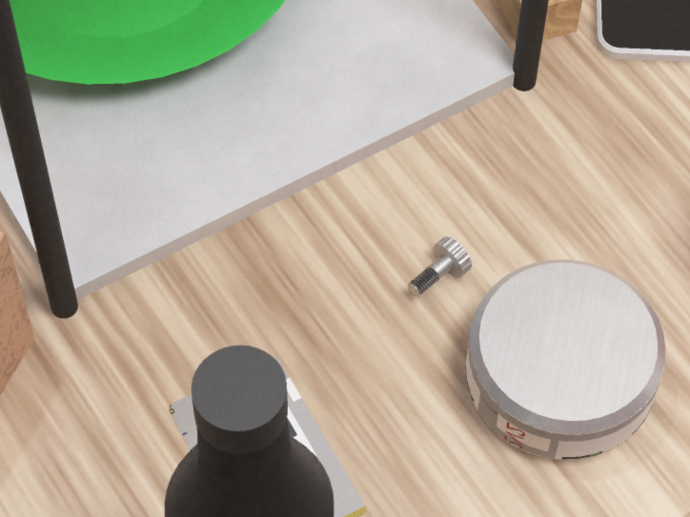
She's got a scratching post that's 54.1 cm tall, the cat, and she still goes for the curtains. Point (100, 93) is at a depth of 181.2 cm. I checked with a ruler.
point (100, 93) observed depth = 181.2 cm.
